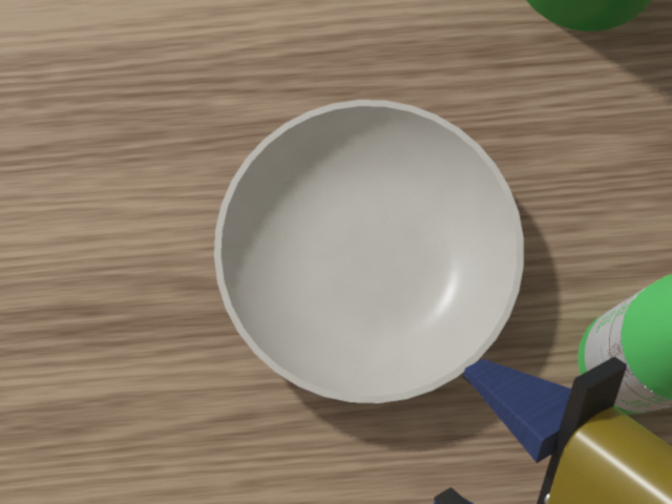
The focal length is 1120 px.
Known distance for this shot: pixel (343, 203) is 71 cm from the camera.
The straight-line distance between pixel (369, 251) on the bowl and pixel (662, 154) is 20 cm.
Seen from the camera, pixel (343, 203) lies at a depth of 71 cm.
